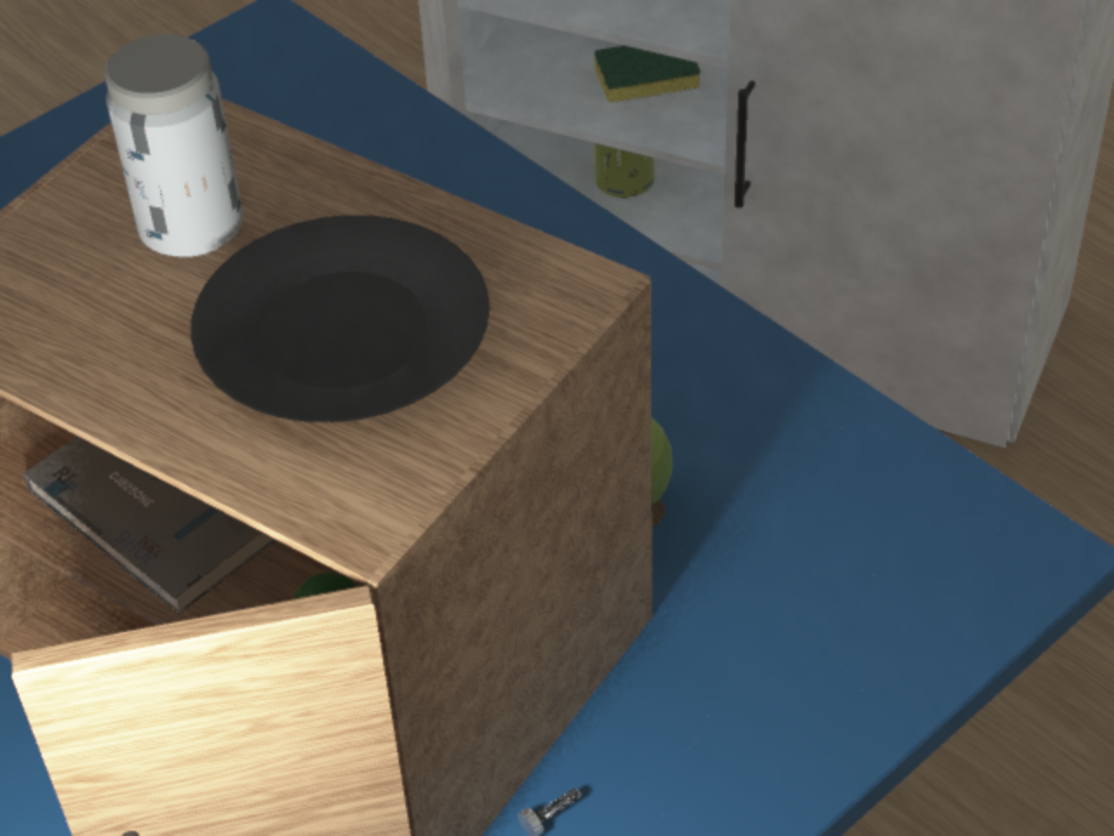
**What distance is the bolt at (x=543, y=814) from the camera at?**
51.3 inches.

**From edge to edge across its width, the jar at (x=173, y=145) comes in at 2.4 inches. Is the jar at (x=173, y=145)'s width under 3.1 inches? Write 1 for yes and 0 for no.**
1

